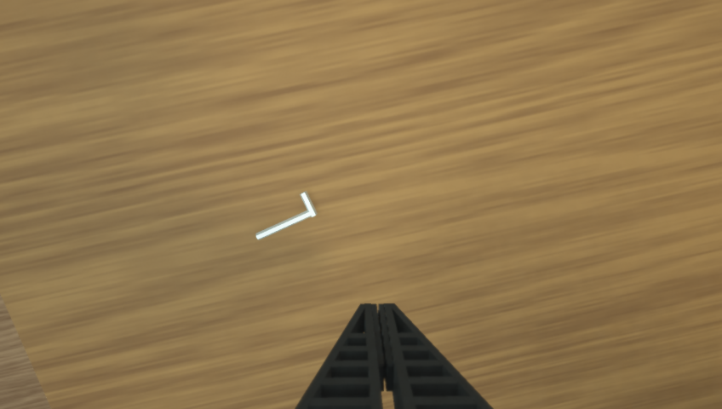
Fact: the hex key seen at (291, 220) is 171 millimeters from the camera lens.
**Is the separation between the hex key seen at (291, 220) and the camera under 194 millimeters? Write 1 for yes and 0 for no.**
1

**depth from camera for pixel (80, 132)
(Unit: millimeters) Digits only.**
161

